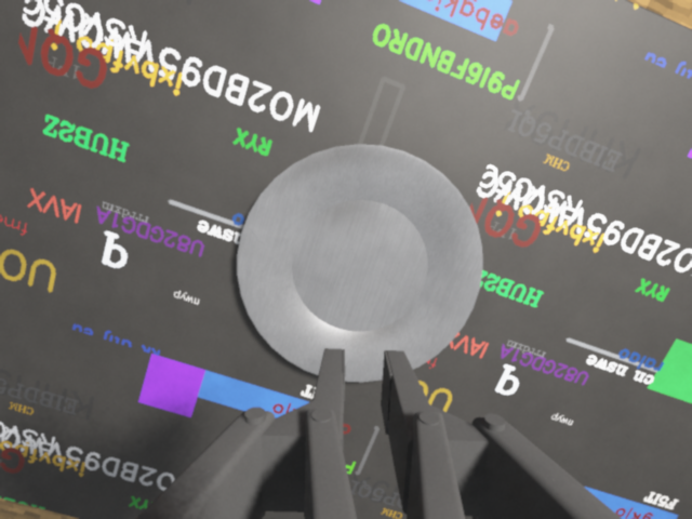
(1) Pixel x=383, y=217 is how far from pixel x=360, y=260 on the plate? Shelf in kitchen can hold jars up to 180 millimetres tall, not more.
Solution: roughly 42 millimetres
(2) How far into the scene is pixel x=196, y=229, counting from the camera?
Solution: roughly 347 millimetres
